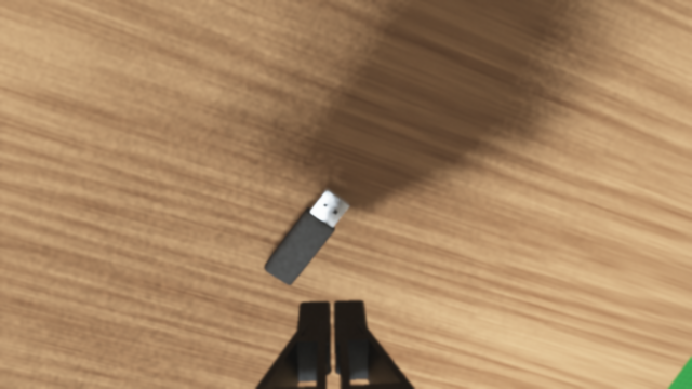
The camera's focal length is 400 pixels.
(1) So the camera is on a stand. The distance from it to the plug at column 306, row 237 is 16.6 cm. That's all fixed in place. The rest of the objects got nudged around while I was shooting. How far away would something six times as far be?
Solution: 99.6 cm
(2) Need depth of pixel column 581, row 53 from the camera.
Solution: roughly 15.7 cm
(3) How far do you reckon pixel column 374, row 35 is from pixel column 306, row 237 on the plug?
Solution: roughly 8.5 cm
